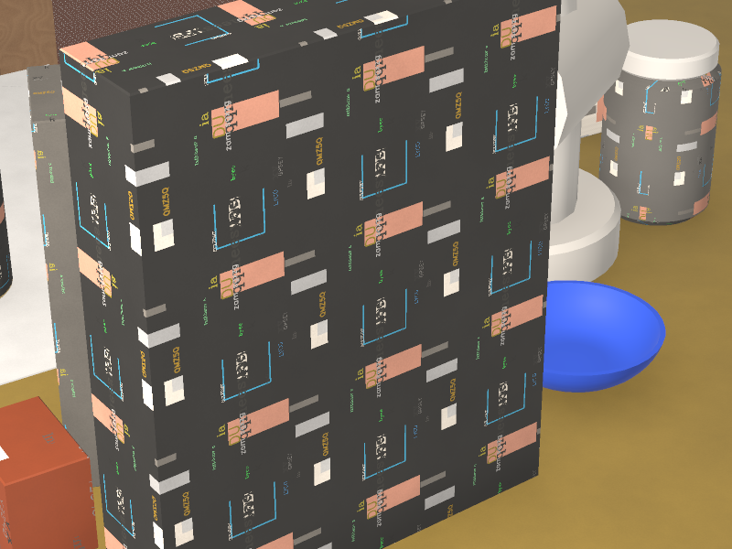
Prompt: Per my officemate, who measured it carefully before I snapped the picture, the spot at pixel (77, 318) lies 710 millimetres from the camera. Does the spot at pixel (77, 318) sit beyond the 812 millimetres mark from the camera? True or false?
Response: false

